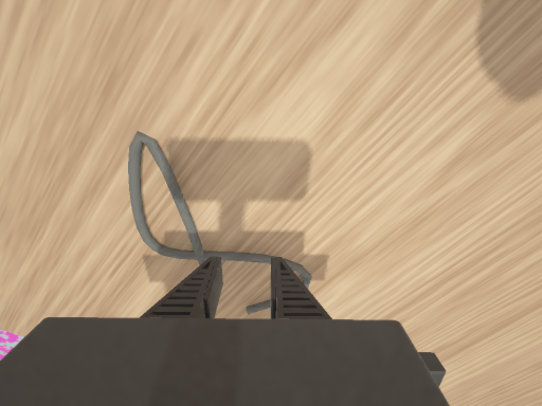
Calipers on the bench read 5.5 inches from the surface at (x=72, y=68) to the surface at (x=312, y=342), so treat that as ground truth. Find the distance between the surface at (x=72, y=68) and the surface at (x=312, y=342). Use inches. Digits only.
5.5
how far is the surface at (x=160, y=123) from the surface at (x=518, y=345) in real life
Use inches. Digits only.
13.6
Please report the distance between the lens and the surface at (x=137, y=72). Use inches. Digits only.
4.1
